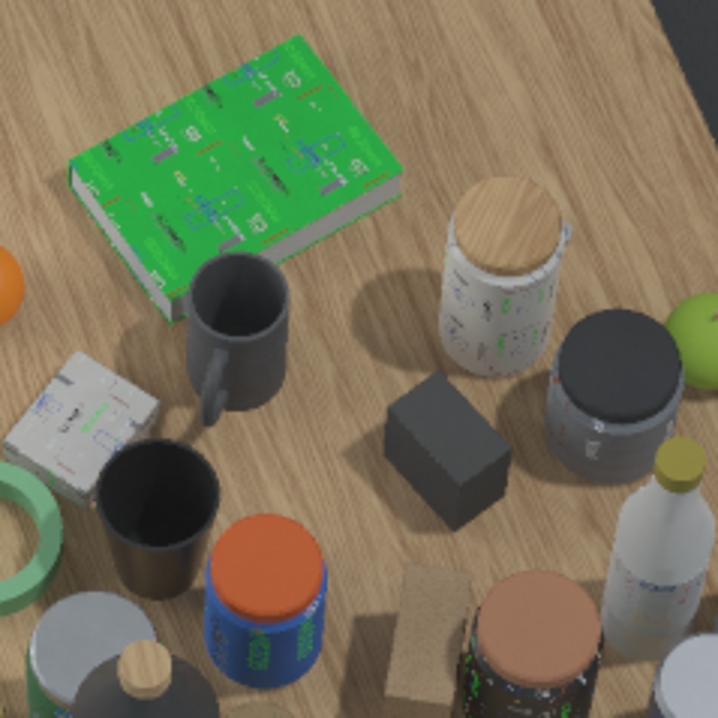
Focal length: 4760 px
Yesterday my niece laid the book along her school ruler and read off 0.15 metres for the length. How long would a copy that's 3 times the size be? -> 0.45 metres
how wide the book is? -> 0.1 metres
